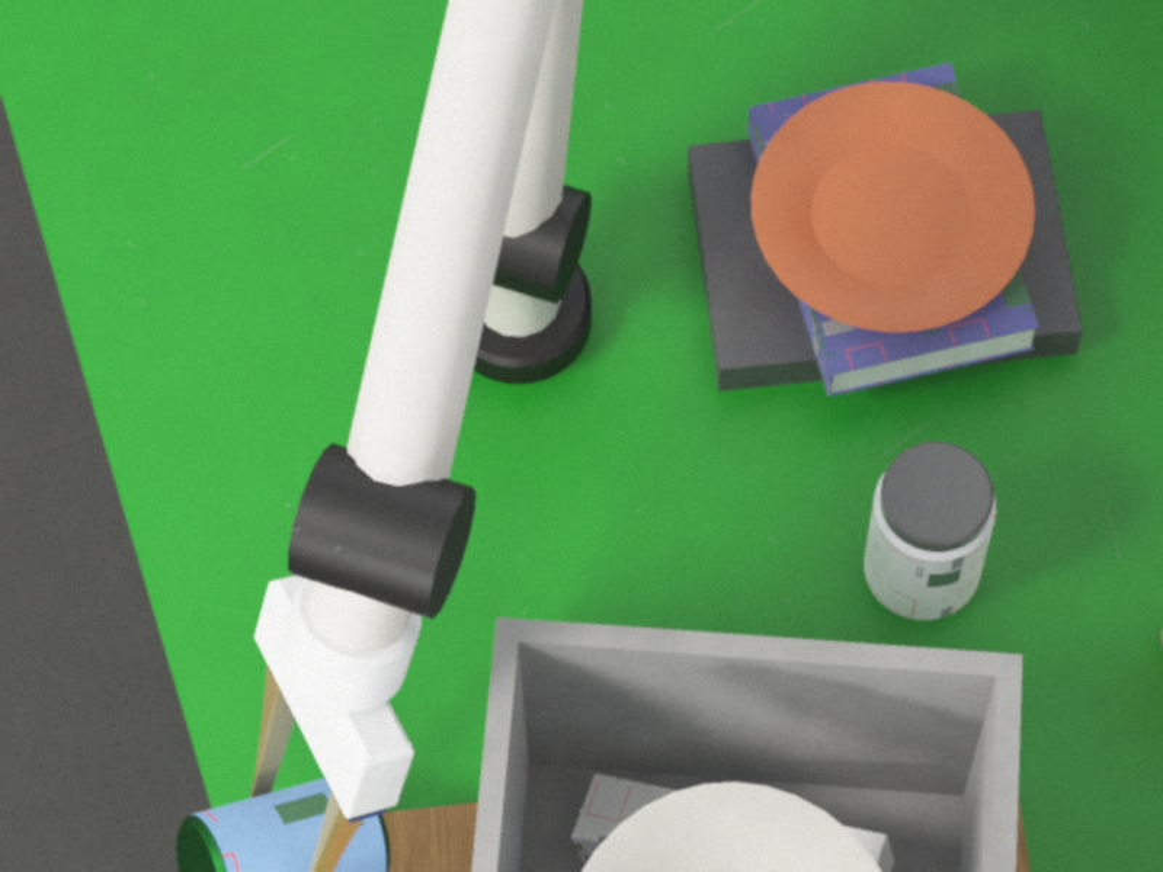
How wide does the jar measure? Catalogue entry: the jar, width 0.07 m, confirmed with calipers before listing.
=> That's given as 0.07 m.
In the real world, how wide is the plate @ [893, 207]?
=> 0.17 m wide.
